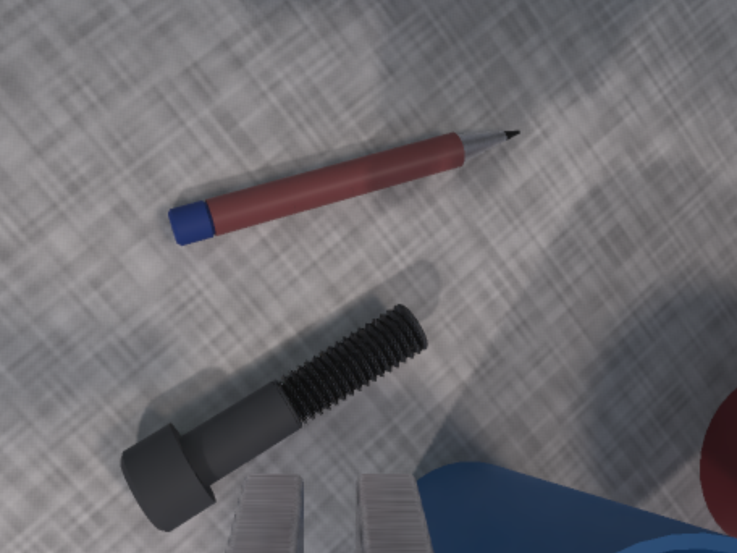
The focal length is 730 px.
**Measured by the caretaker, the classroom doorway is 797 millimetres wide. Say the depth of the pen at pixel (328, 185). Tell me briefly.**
Relative to the camera, the pen at pixel (328, 185) sits at a depth of 206 millimetres.

